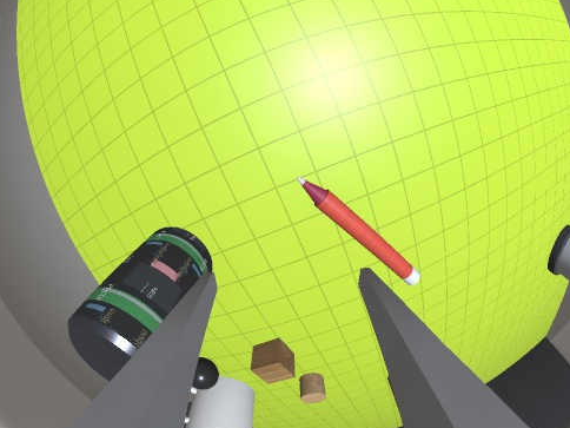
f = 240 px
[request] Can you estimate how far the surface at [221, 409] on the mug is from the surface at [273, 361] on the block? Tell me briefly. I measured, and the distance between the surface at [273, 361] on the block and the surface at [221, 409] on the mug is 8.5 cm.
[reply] I get 8.5 cm.
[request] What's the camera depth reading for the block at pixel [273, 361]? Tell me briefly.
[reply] 15.3 cm from the camera.
